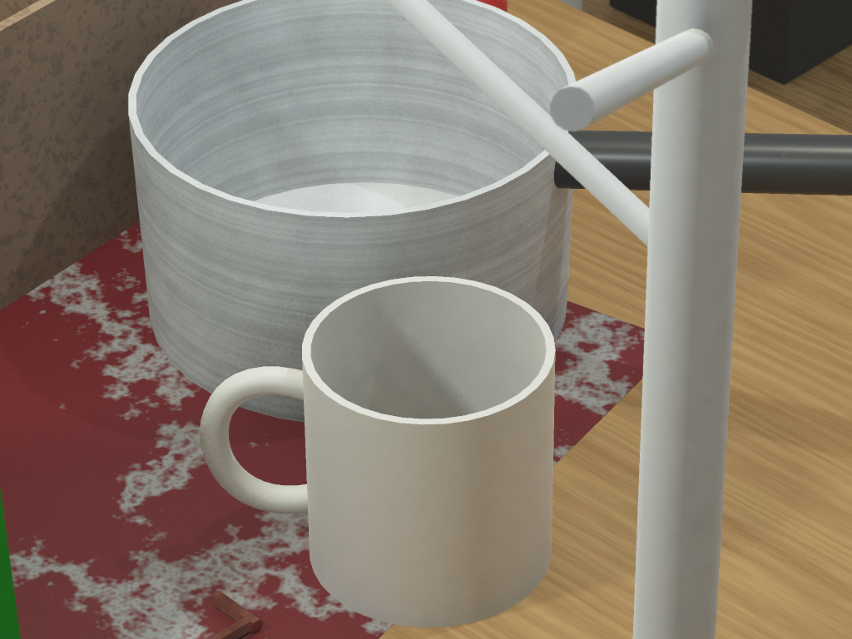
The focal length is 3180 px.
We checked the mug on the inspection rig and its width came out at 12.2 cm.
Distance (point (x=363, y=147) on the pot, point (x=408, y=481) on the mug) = 28 cm
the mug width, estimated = 12.2 cm
